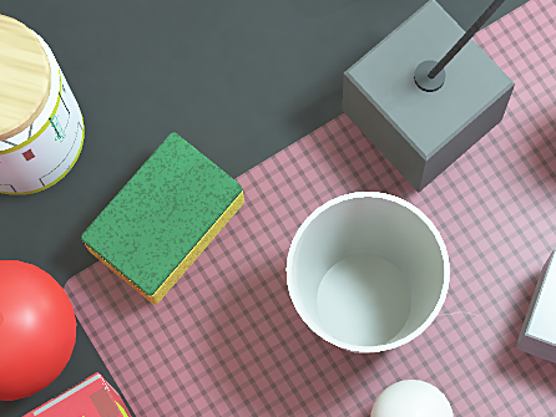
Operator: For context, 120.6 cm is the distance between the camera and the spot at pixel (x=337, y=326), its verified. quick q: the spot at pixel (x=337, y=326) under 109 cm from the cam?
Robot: No
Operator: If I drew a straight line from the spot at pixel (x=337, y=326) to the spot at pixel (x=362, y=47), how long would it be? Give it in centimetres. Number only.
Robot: 21.5
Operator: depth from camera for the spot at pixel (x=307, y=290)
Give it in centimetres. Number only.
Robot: 116.7
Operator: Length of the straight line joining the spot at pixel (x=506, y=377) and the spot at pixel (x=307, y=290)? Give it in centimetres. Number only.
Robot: 16.1
